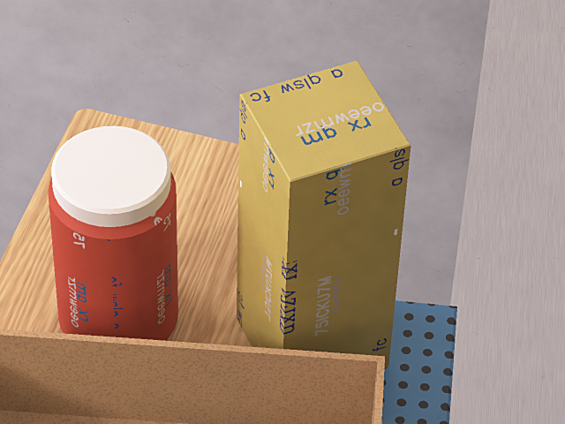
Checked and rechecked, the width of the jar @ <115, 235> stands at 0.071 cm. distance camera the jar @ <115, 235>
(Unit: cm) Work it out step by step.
0.071 cm can't be right, so I'll go by the picture.
Physical size ~ 7.1 cm
Opposite edges: (51, 235), (176, 232)
Size in the image = sqrt((176 - 51)**2 + (235 - 232)**2) = 125 px
Focal length ~ 2200 px
Distance from the camera = focal length * physical size / size in the image = 2200 * 7.1 / 125 = 125.0 cm
